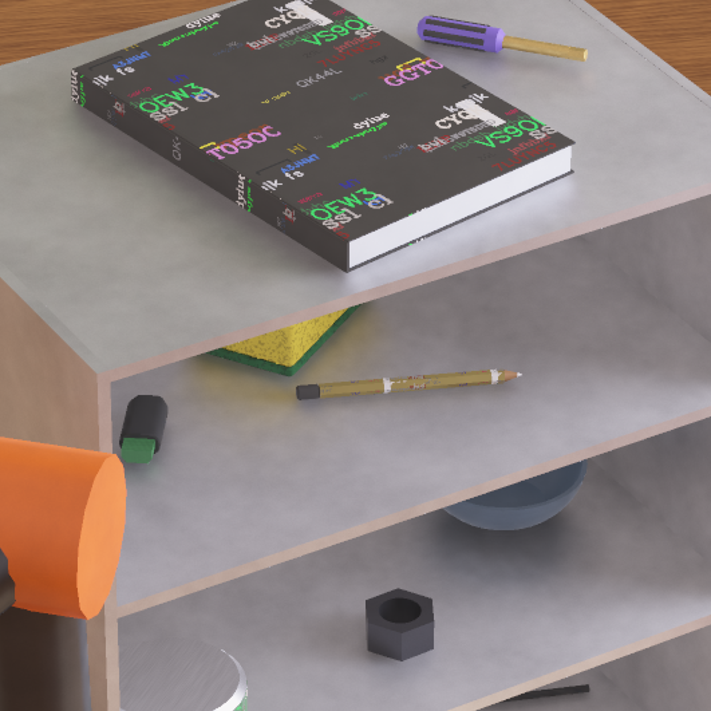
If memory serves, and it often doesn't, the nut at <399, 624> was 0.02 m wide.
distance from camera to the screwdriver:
2.61 m
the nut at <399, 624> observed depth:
2.63 m
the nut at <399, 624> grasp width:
0.04 m
